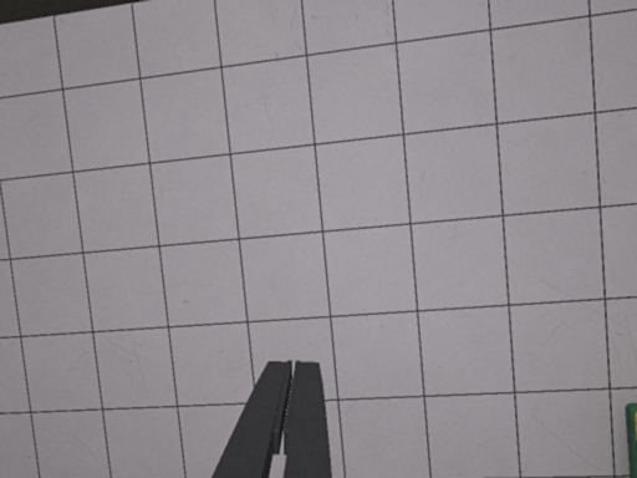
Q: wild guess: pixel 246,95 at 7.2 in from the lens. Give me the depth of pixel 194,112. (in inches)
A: around 8.2 in
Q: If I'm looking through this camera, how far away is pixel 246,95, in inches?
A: around 8 in
